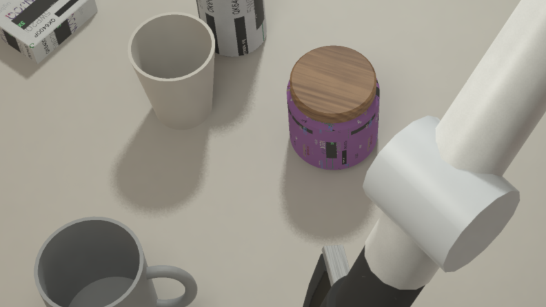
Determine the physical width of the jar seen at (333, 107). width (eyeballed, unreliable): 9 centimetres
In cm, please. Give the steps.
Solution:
Distance ≈ 104.4 cm
Opposite edges: (288, 107), (379, 107)
Apparent span = 379 − 288 = 91 px
Focal length ≈ 1160 px
Real span = distance × apparent span ÷ focal length = 104.4 × 91 ÷ 1160 = 8.2 cm
